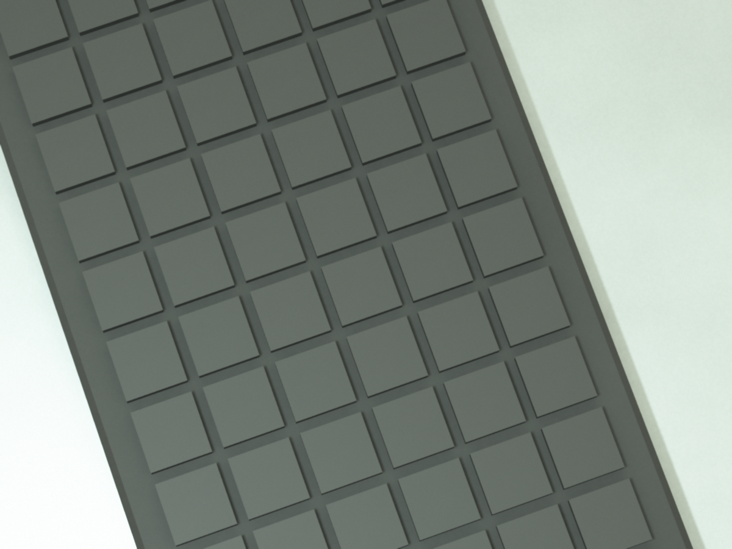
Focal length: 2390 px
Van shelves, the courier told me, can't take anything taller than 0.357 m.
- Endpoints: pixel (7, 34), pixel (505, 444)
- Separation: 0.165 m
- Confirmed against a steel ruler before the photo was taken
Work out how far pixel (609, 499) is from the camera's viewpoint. Around 0.59 m
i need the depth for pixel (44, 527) Around 0.605 m
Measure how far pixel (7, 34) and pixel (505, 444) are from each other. 0.165 m
